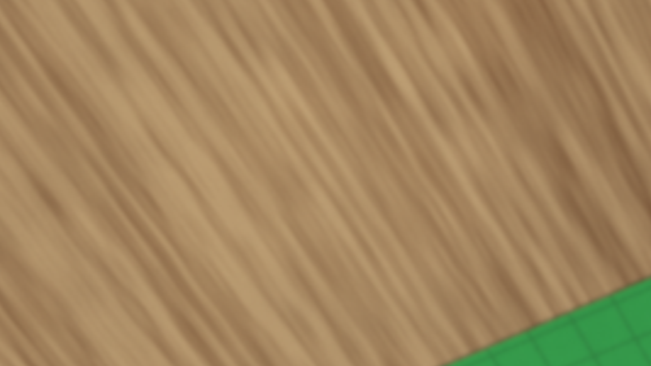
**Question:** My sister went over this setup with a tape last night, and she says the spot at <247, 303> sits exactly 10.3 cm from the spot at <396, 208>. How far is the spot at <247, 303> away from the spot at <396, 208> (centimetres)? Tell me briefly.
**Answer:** 10.3 cm

